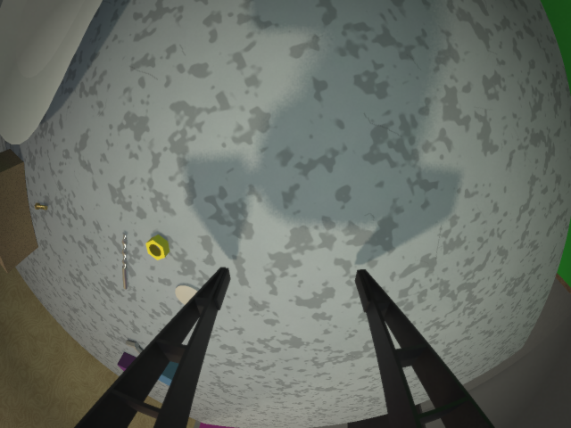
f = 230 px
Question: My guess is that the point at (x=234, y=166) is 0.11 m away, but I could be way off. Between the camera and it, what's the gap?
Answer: 0.1 m

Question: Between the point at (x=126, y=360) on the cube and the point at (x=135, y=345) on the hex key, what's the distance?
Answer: 0.071 m

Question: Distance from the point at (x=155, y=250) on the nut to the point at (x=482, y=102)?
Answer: 0.202 m

